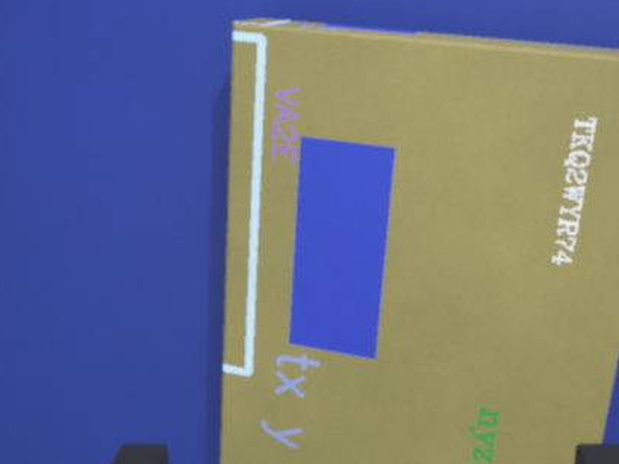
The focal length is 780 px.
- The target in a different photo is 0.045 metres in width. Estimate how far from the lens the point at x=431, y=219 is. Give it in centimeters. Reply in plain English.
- The scene depth at the point at x=431, y=219 is 18cm.
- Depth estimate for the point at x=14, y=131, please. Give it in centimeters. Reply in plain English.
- The distance between the lens and the point at x=14, y=131 is 23cm.
